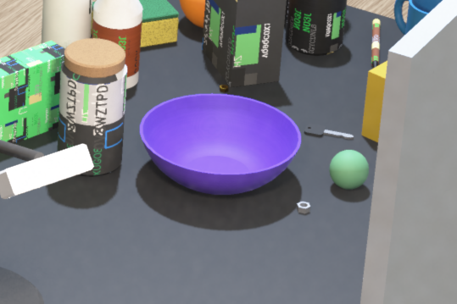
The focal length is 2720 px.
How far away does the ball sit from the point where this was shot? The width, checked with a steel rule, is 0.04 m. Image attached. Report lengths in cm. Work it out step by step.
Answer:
Physical size ≈ 4.0 cm (your figure)
Opposite edges: (335, 156), (363, 183)
Apparent size = √((363 - 335)² + (183 - 156)²) = 39 px
Distance from the camera = focal length · physical size / apparent size = 2720 · 4.0 / 39 = 279.0 cm
